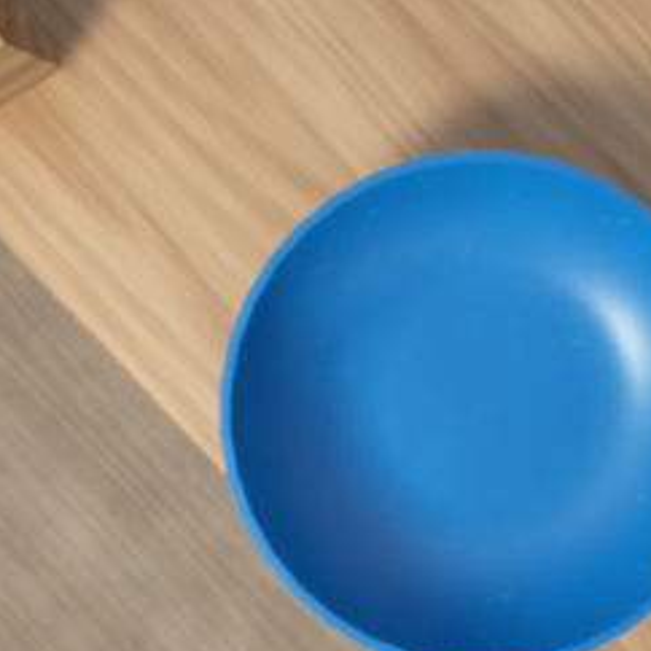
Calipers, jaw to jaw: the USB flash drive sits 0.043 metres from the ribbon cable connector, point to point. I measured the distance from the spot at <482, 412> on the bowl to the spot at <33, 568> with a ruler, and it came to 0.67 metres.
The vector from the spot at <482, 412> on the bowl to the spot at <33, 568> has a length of 0.67 metres.
